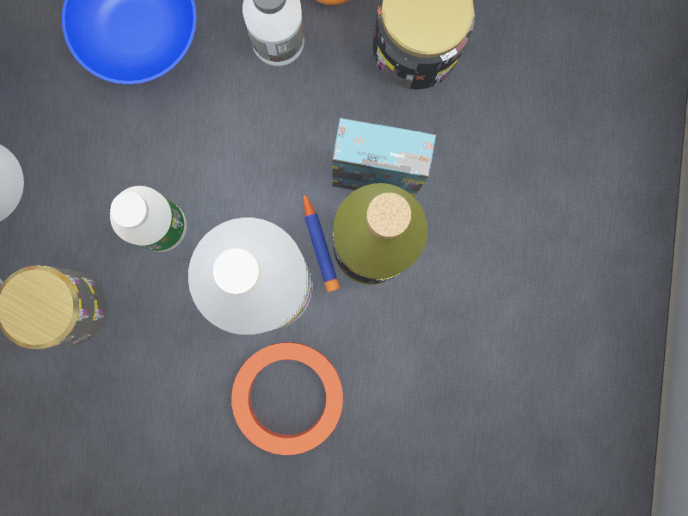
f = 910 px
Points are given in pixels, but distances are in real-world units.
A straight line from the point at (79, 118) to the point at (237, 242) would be 36cm long.
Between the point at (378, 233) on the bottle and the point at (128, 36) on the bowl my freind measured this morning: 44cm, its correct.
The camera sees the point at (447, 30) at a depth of 81cm.
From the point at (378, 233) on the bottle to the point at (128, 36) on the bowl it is 44cm.
